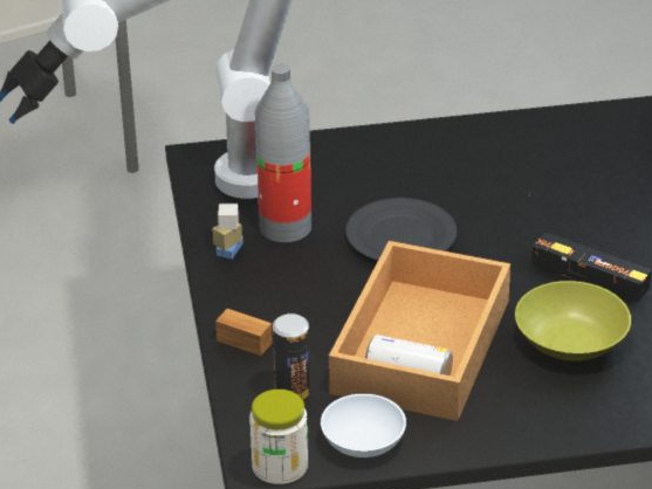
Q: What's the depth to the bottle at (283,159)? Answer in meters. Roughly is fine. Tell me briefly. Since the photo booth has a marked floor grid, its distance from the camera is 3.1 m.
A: 3.1 m from the camera.
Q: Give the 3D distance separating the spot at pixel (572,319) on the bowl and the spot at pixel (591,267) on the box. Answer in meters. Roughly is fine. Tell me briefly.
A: Straight line: 0.1 m.
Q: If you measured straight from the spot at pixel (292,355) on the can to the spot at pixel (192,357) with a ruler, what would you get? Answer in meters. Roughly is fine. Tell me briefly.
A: 1.1 m
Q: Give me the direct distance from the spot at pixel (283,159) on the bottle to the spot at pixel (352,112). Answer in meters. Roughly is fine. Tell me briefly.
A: I get 1.6 m.
